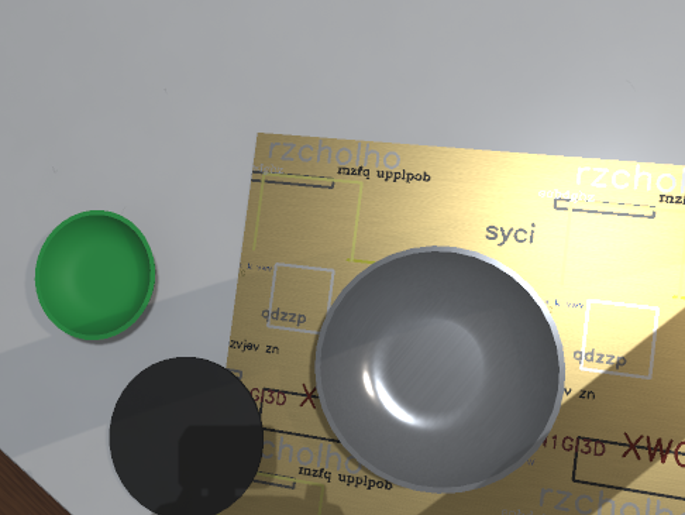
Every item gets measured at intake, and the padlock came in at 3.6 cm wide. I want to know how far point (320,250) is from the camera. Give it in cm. 38.5 cm
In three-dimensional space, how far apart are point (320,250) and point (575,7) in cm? 20.4 cm
